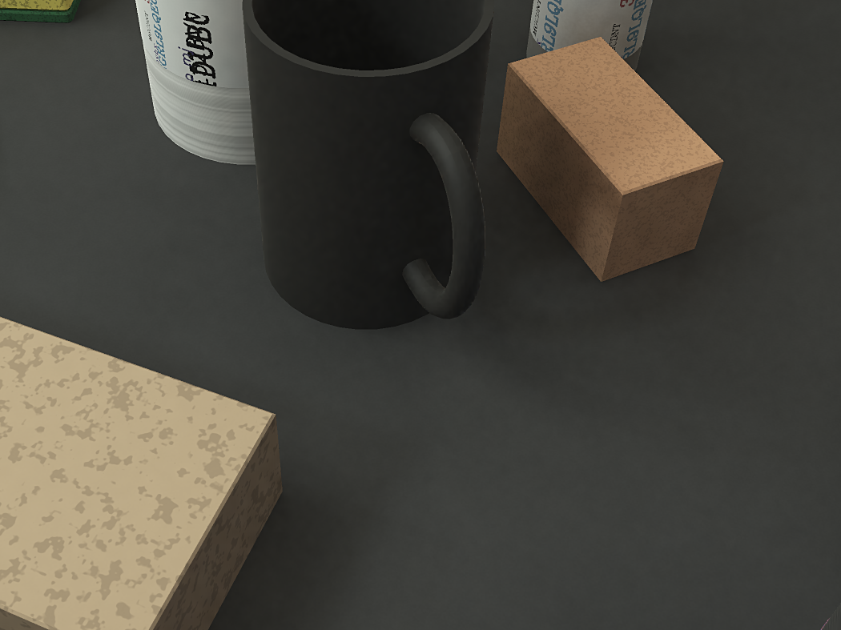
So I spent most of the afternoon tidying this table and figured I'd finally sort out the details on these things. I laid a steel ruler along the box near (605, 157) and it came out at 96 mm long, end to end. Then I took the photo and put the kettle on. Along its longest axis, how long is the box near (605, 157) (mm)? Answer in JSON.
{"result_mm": 96}
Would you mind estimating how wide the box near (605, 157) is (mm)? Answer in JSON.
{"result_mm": 61}
